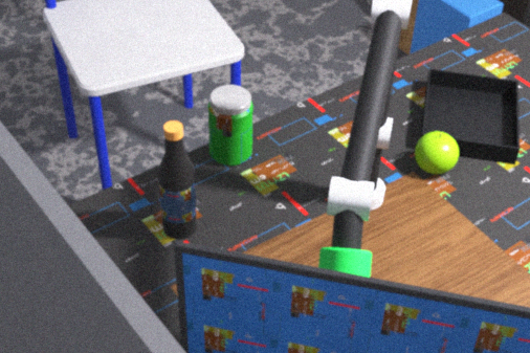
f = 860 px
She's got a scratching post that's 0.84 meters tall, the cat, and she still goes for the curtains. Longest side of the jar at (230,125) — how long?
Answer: Estimated 0.15 meters.
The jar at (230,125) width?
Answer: About 0.08 meters across.
